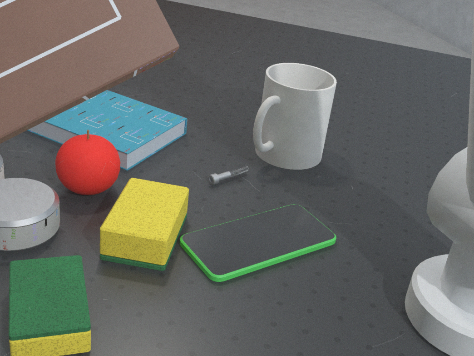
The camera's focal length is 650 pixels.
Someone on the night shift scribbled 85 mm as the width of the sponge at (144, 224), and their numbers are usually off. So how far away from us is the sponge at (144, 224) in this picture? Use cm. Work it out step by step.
Physical size ~ 7.4 cm
Edges: (106, 216), (180, 230)
Apparent size = sqrt((180 - 106)**2 + (230 - 216)**2) = 75 px
Distance = focal length * physical size / apparent size = 650 * 7.4 / 75 = 64.1 cm
